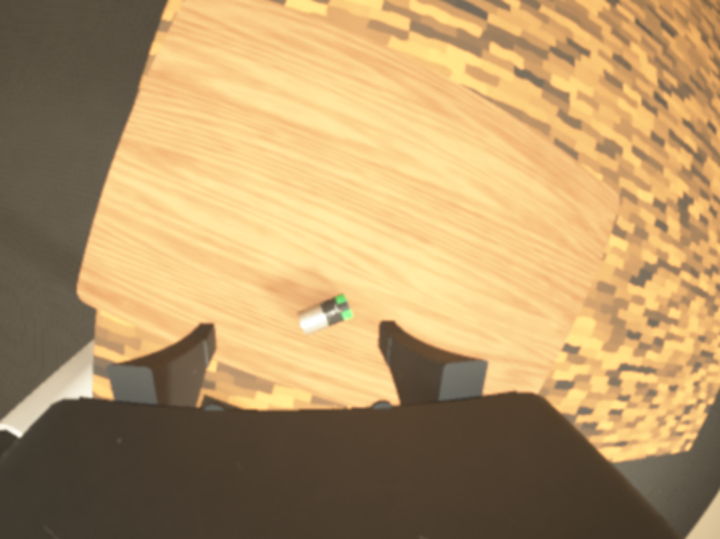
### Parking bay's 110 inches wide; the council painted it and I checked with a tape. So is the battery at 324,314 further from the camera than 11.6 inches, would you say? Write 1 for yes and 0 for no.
1

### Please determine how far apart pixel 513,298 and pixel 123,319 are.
Estimated: 17.3 inches.

